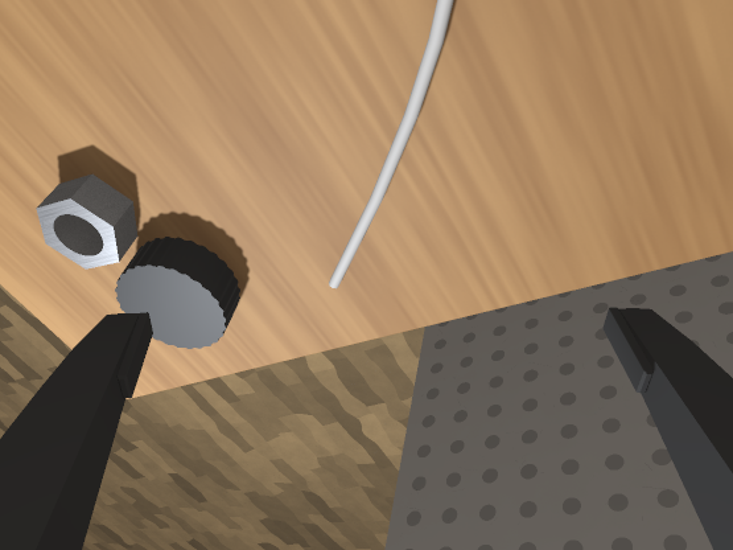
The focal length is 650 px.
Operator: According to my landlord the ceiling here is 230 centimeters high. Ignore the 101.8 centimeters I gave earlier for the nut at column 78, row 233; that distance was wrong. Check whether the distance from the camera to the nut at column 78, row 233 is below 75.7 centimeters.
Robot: Yep
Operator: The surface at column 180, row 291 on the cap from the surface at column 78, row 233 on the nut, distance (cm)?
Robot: About 5 centimeters
